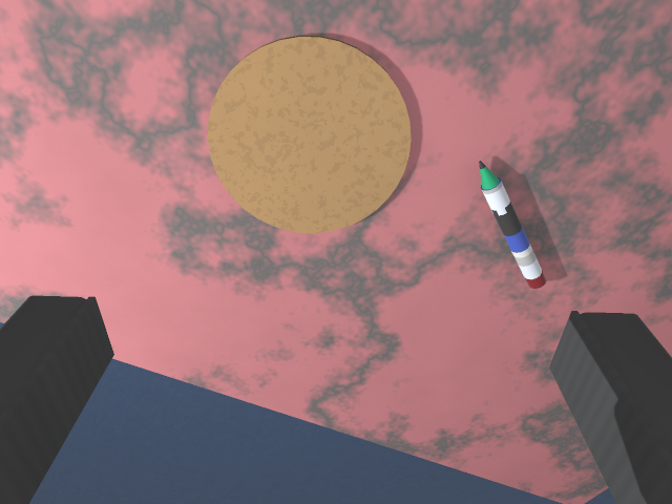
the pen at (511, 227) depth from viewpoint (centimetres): 25.1
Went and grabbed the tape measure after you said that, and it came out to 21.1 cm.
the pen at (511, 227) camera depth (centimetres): 21.1
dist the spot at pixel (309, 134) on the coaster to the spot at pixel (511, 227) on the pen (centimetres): 10.1
